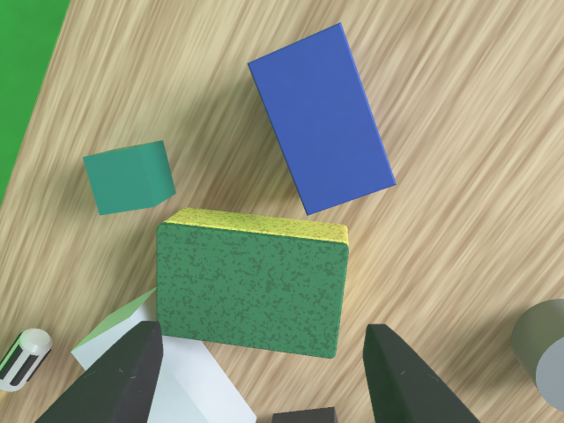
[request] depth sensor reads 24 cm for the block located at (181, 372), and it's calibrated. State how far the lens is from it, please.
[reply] Relative to the camera, the block located at (181, 372) sits at a depth of 24 cm.
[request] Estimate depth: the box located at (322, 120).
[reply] The camera is separated from the box located at (322, 120) by 18 cm.
